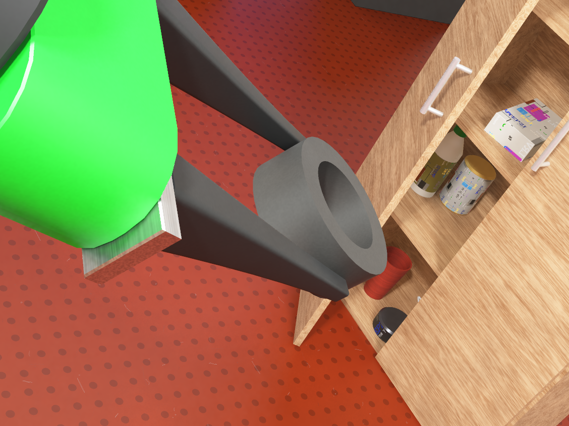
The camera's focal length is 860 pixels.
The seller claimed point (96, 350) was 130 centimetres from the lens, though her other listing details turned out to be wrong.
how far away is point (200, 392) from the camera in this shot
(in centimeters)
Approximately 149.9 centimetres
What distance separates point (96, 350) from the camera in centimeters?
Approximately 147 centimetres
